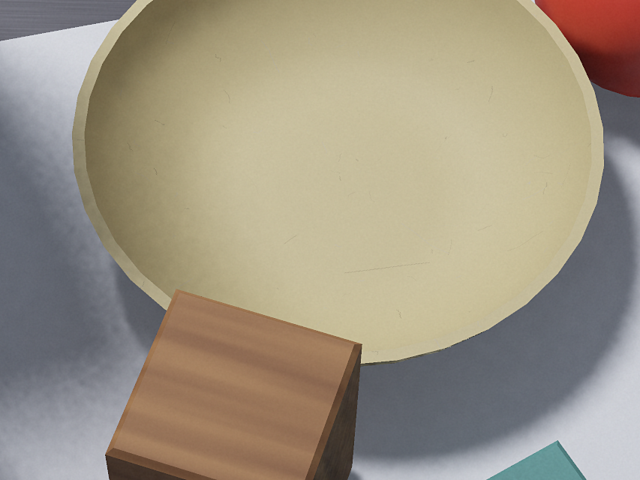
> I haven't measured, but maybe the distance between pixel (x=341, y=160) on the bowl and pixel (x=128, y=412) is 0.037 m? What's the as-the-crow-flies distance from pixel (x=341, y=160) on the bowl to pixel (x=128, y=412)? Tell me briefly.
Around 0.127 m, point to point.
